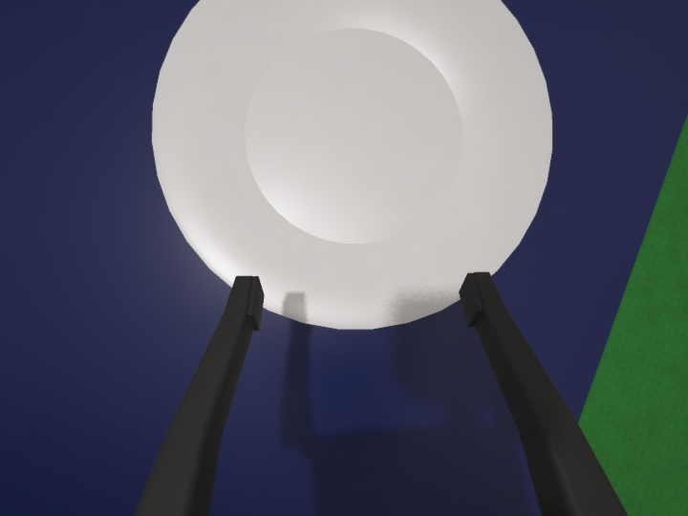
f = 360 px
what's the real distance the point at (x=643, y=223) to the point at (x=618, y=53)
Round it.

The 3D distance between the point at (x=643, y=223) and the point at (x=618, y=53) comes to 11 cm.

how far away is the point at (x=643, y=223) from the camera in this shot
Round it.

In camera coordinates, the point at (x=643, y=223) has a depth of 22 cm.

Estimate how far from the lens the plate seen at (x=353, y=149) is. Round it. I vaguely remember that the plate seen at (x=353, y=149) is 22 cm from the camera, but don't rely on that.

Seen from the camera, the plate seen at (x=353, y=149) lies at a depth of 21 cm.

